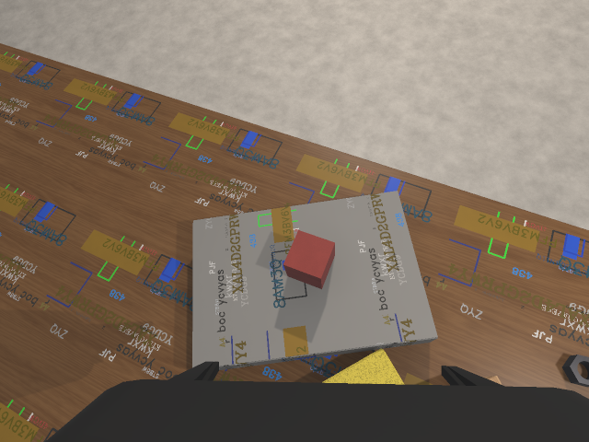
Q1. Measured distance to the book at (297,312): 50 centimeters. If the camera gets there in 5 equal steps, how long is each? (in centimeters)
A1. 10 centimeters

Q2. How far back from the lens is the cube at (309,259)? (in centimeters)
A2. 47.6 centimeters

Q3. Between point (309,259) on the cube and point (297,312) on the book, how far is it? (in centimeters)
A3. 8 centimeters

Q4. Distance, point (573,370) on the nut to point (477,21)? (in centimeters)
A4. 196.4 centimeters

